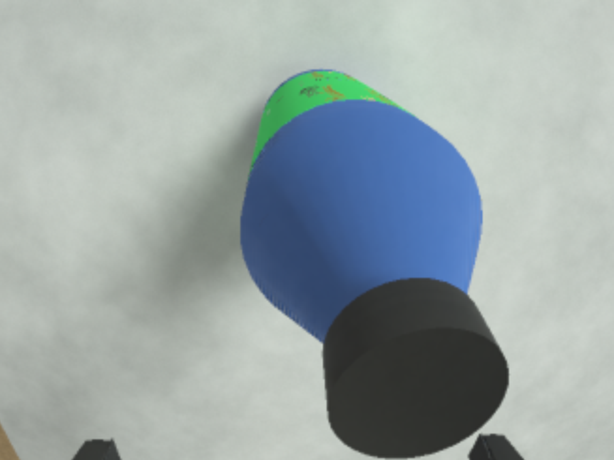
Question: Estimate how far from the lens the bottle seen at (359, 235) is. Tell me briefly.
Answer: It's about 3.2in away.

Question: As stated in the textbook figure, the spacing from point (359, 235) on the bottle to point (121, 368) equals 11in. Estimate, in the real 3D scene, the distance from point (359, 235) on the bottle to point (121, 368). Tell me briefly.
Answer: 11in

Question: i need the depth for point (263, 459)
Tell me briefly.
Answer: 13.6in from the camera.

